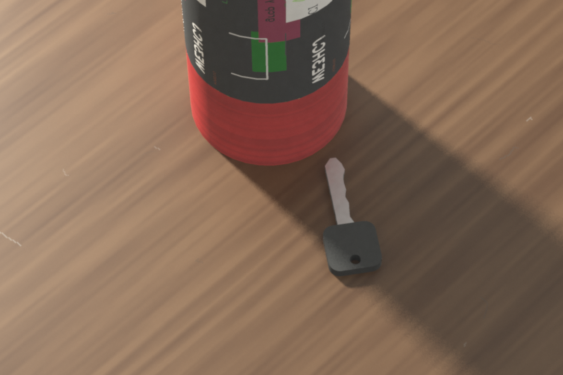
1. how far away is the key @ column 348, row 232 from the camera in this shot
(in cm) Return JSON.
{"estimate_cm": 61.5}
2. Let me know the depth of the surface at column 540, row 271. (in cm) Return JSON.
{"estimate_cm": 61.1}
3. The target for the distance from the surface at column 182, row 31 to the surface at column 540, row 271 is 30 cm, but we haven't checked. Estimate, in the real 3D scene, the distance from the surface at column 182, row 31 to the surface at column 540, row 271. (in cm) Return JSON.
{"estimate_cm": 17.2}
